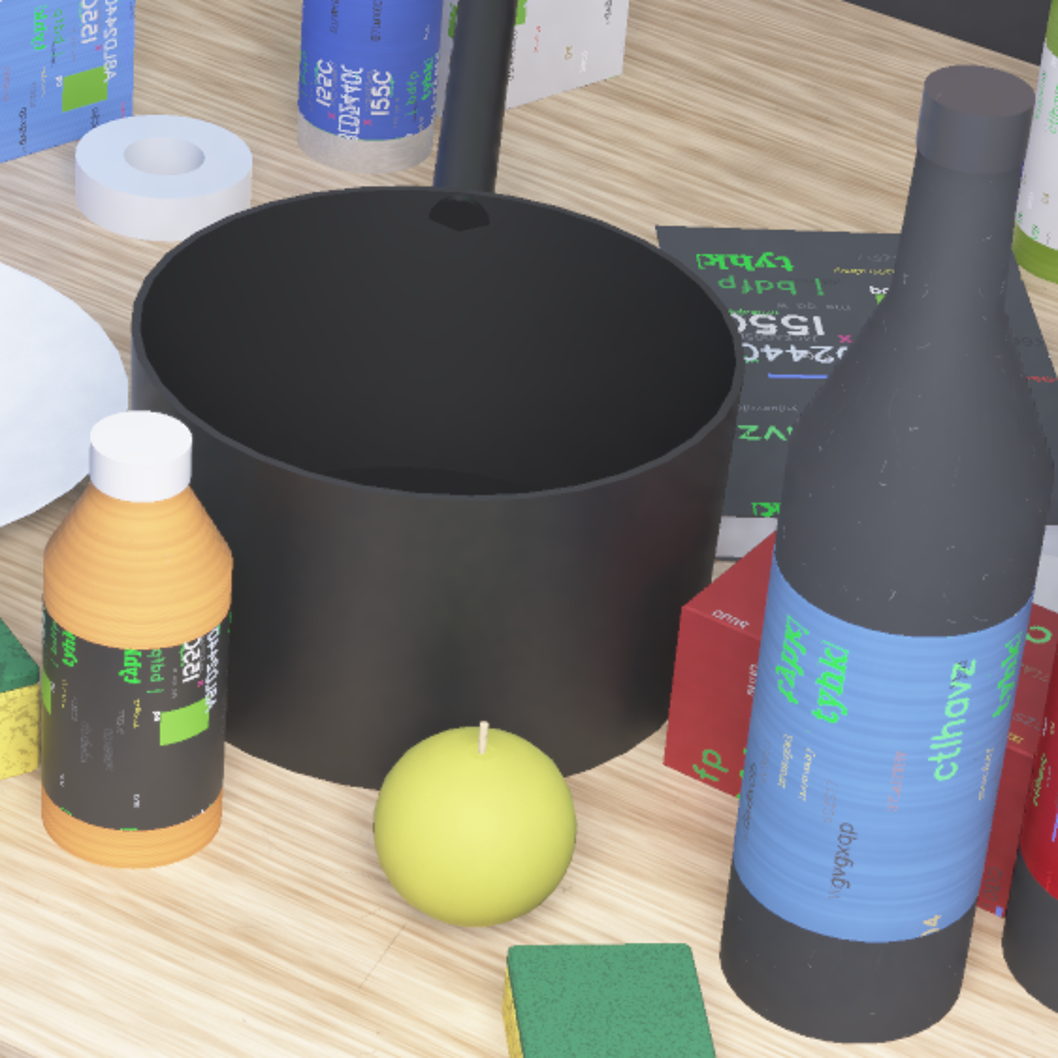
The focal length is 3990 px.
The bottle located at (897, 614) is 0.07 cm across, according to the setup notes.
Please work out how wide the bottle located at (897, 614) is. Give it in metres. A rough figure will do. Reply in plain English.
About 0.07 m, going by the photo. Is 0.07 cm a typo?

